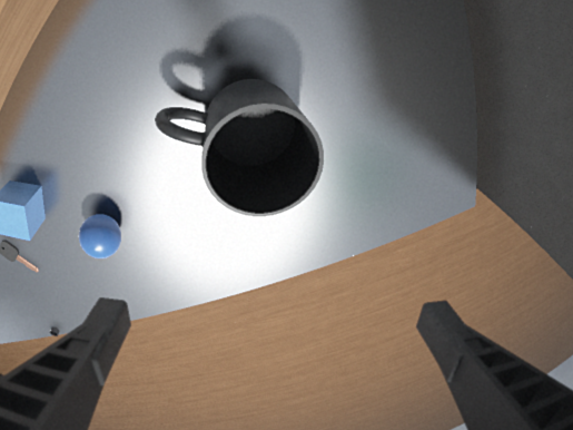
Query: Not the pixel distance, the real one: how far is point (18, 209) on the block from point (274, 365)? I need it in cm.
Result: 159.3 cm
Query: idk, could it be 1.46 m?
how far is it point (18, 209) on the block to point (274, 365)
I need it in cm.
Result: 159.3 cm
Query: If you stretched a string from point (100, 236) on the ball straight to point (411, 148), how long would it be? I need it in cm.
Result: 30.9 cm
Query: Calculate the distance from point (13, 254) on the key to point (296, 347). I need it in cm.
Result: 142.7 cm
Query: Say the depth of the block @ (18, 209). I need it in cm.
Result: 24 cm
